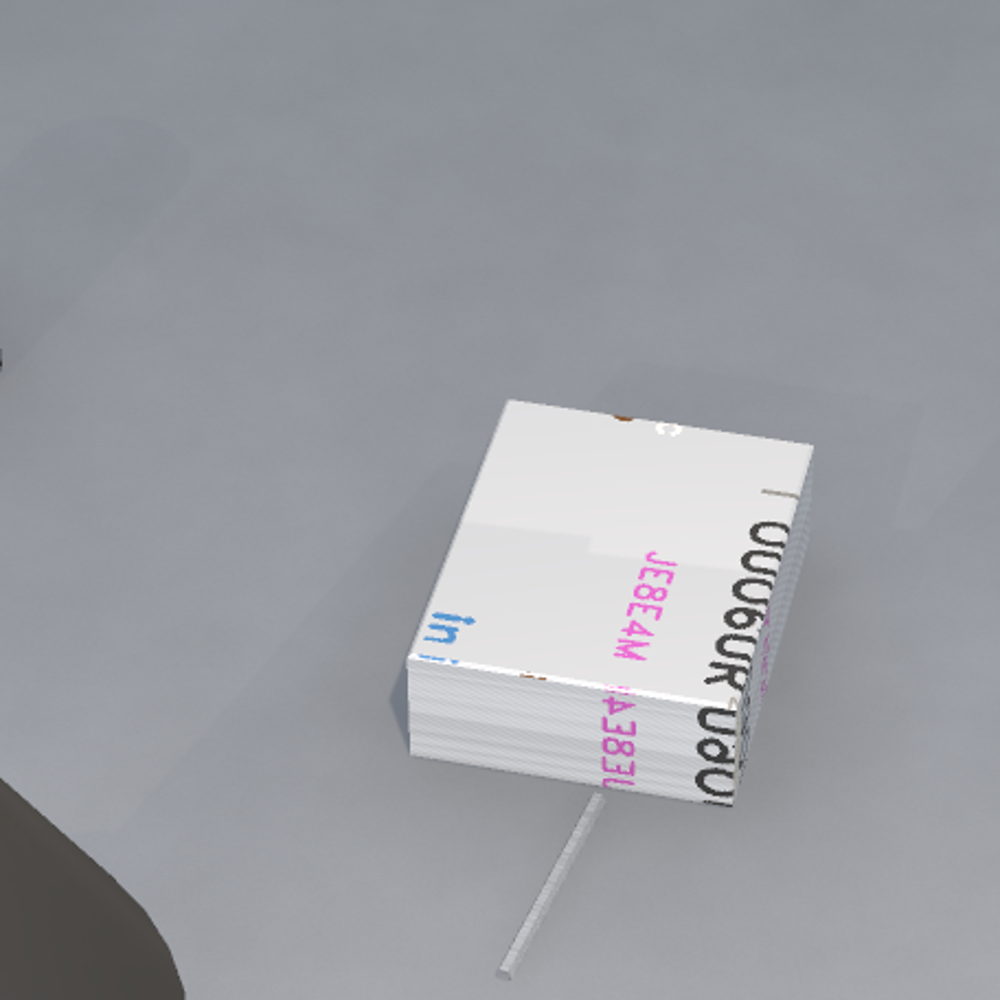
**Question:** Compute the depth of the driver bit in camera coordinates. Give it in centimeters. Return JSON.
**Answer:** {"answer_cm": 84}

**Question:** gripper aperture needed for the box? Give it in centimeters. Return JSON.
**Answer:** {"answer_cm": 7.5}

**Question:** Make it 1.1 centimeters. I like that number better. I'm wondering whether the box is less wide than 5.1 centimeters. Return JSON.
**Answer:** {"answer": false}

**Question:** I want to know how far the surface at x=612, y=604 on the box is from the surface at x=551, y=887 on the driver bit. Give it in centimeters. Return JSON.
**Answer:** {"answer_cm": 6.4}

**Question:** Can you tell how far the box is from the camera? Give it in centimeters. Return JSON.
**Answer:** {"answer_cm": 86.6}

